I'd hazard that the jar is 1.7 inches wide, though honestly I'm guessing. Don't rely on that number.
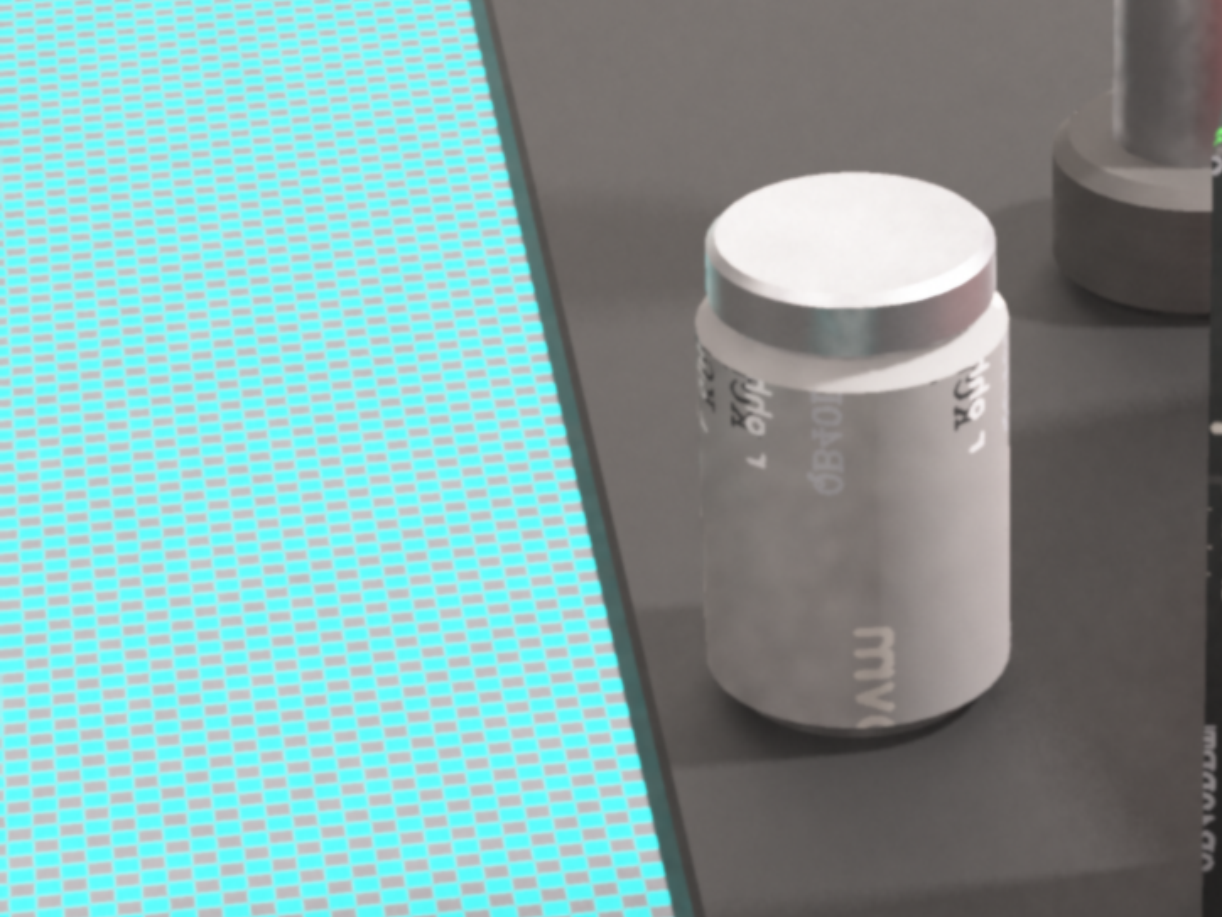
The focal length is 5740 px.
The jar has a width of 2.5 inches.
